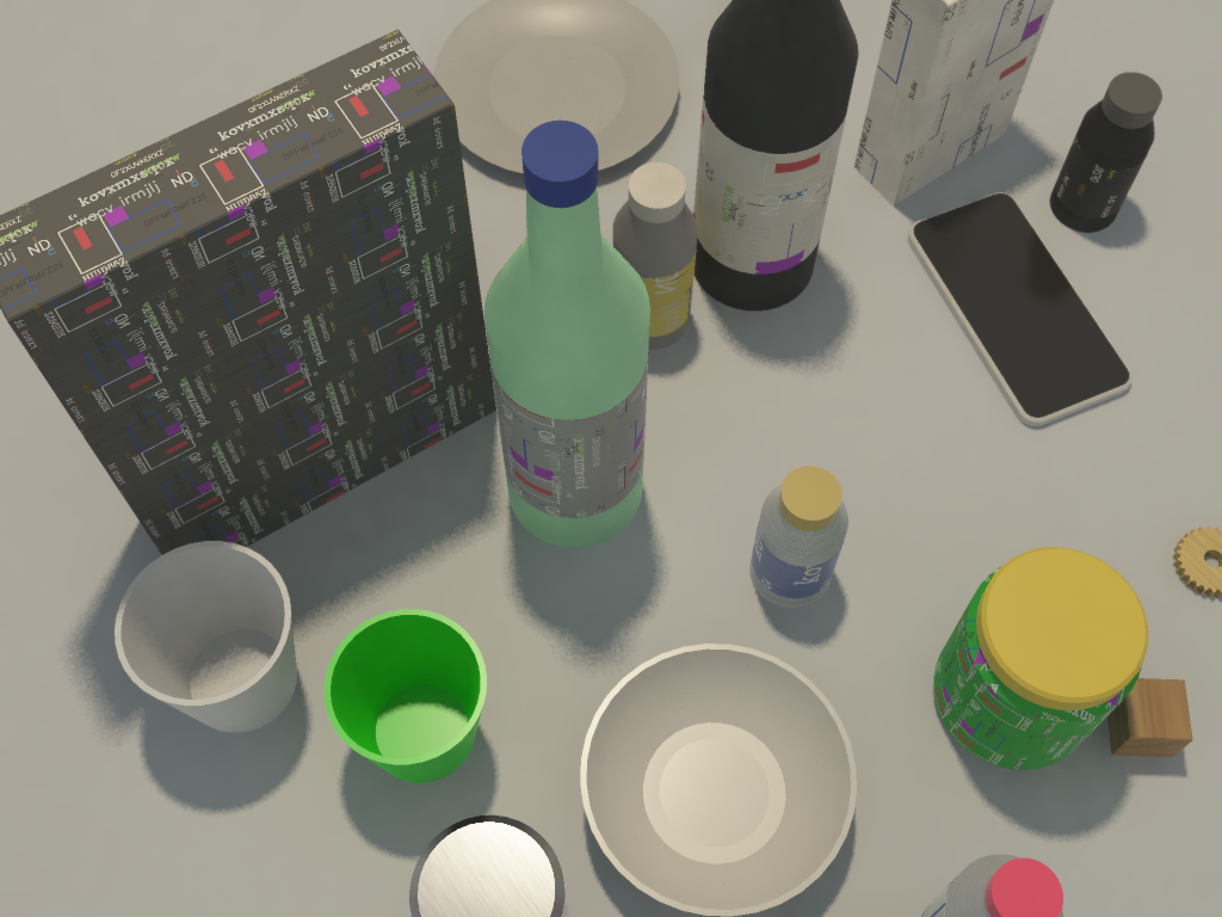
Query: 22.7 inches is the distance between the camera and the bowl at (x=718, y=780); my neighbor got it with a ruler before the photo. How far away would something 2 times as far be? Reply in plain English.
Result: It works out to 45.4 inches.
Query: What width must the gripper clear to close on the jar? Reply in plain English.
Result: 2.4 inches
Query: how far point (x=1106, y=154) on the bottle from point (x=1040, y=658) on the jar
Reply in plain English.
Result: It comes to 9.6 inches.
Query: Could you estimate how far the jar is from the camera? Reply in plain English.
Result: Depth: 20.4 inches.
